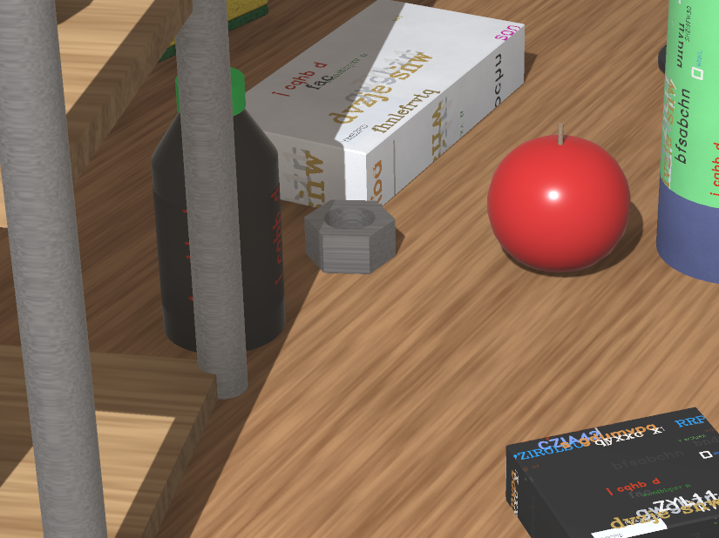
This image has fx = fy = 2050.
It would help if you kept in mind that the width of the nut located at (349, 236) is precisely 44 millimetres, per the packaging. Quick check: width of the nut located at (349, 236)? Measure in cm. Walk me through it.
Real size = 4.4 cm (your figure)
There's nothing to calculate: the width is 4.4 cm.
